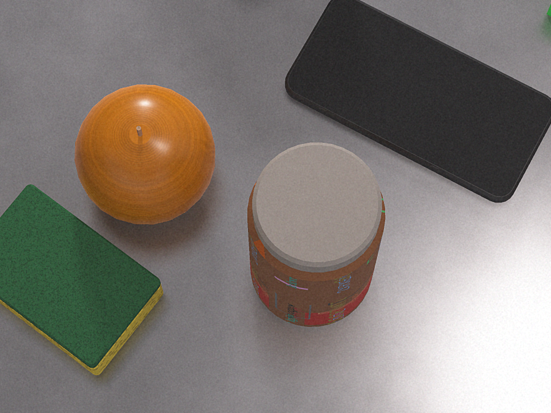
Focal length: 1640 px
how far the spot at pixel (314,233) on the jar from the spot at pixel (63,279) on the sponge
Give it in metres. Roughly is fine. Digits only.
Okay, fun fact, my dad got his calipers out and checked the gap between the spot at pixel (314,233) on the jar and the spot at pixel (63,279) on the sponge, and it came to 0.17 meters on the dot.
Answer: 0.17
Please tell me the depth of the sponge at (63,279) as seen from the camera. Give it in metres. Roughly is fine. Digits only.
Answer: 0.89
